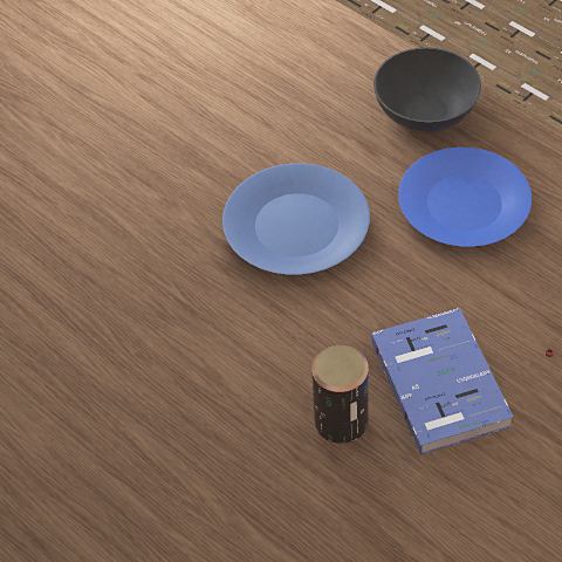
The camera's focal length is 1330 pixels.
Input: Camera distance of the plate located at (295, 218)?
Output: The camera sees the plate located at (295, 218) at a depth of 1.8 metres.
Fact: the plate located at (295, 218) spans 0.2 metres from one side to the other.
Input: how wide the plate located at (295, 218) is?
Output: The true width of the plate located at (295, 218) is 0.2 metres.
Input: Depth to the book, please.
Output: Measured from the camera, the book is 1.6 metres away.
